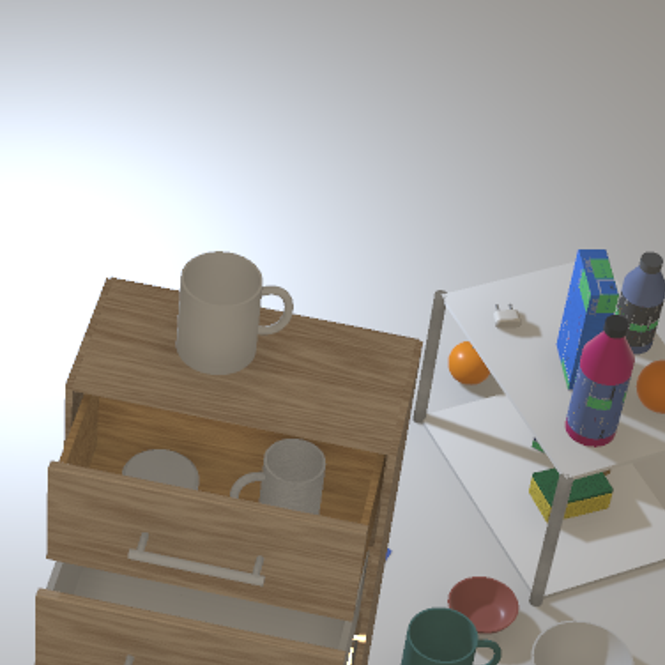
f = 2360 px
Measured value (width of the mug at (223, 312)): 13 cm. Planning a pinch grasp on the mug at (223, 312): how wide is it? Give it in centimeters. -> 13
